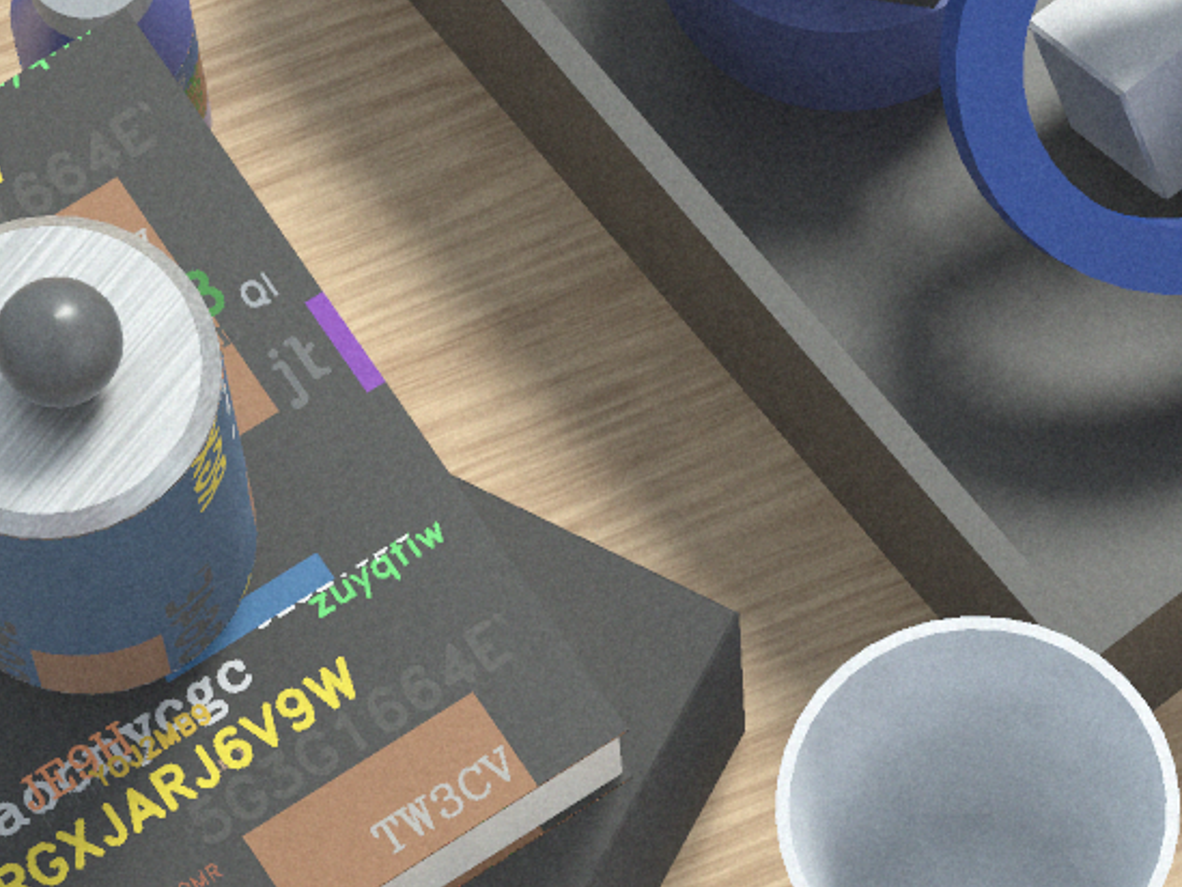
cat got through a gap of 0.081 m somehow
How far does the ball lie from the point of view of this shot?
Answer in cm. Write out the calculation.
Real span: about 2.7 cm
Opposite edges: (11, 296), (103, 387)
Span in the image = sqrt((103 - 11)^2 + (387 - 296)^2) = 129 px
Focal length: about 8140 px
Depth = focal length * real span / span in the image = 8140 * 2.7 / 129 = 170.4 cm
